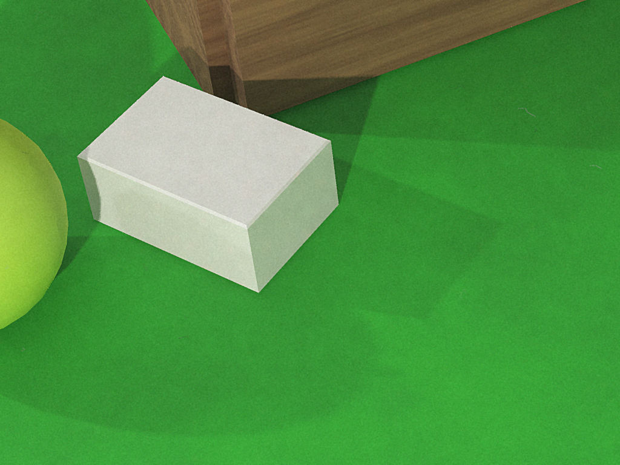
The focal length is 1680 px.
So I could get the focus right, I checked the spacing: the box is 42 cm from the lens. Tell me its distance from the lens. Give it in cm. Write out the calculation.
Distance ≈ 42.0 cm (given)
No estimate is needed, so the answer is 42.0 cm.
